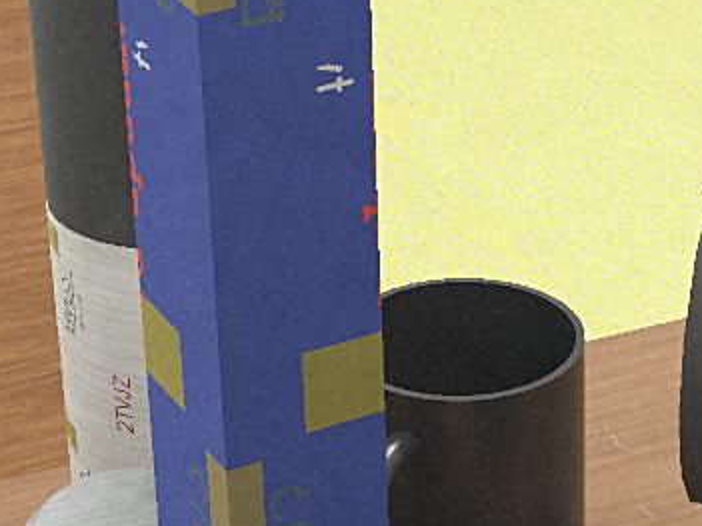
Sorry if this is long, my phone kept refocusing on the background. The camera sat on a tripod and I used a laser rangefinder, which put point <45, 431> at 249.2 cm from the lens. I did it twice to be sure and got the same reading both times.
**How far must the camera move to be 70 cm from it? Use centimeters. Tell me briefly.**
That would be 179.2 cm.

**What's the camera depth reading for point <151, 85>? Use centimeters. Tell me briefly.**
It's 60.6 cm away.

